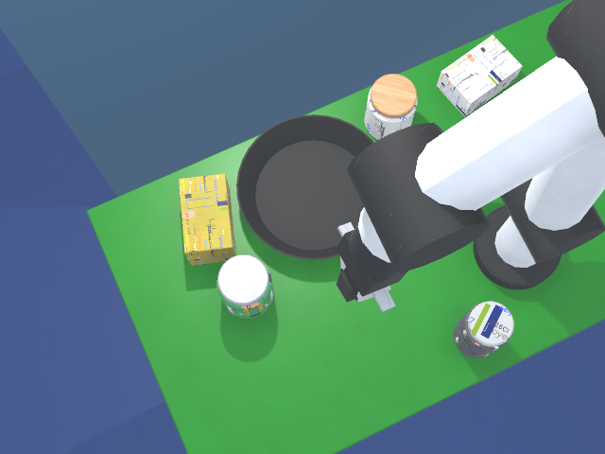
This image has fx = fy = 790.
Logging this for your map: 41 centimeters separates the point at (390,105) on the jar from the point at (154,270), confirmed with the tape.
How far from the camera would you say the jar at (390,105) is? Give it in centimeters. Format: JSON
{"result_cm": 110.5}

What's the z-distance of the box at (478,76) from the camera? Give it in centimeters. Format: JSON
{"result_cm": 116.8}

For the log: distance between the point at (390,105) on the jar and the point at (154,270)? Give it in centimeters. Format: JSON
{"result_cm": 41}

